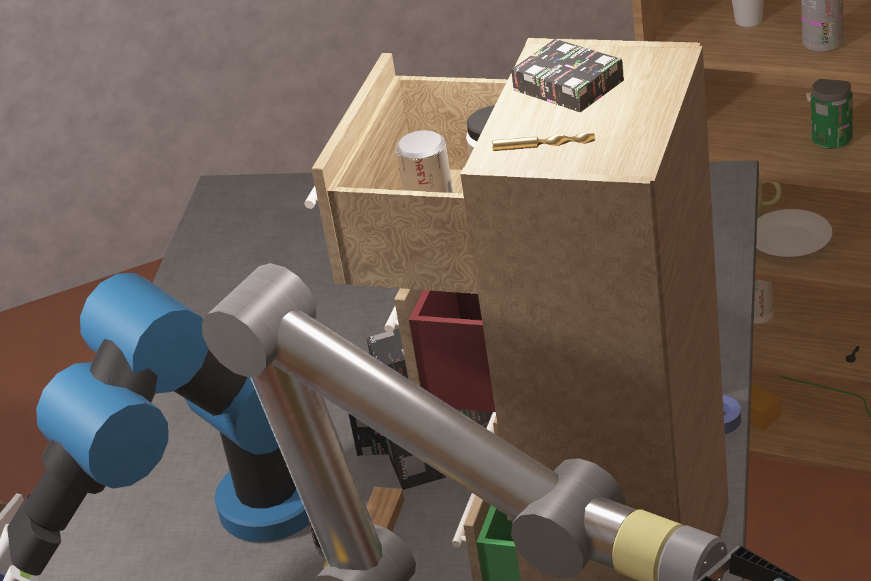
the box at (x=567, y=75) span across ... 0.1 m.
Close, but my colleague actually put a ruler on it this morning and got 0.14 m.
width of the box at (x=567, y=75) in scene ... 0.14 m.
